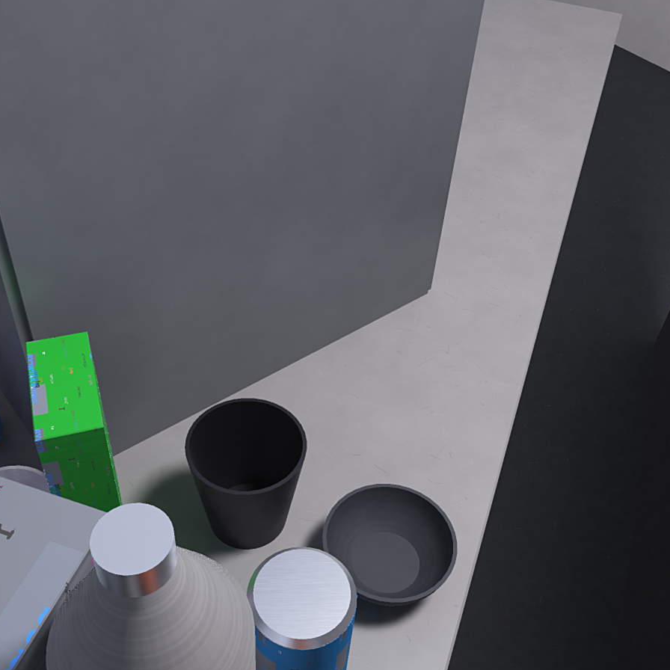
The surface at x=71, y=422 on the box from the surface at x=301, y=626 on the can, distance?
18.4 cm

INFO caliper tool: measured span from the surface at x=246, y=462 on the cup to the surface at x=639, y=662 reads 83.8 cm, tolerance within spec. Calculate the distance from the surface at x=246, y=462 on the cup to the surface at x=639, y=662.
83.8 cm

